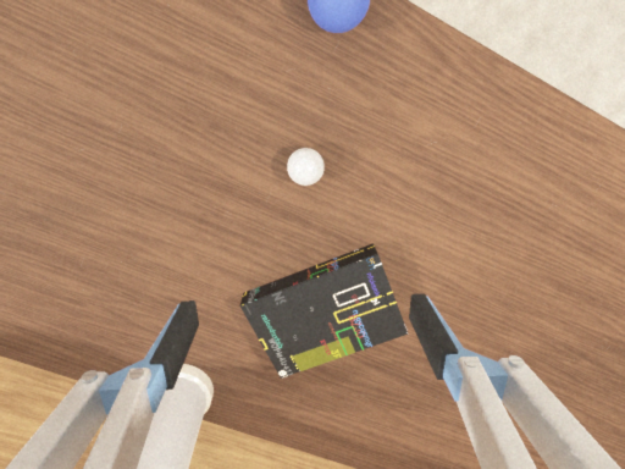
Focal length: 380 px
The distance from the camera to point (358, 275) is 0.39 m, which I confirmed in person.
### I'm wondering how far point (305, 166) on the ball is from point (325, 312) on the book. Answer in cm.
16cm

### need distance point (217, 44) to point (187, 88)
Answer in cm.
It comes to 4.8cm.

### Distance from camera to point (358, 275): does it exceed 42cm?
no

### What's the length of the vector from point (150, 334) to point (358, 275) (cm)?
I get 25.4cm.

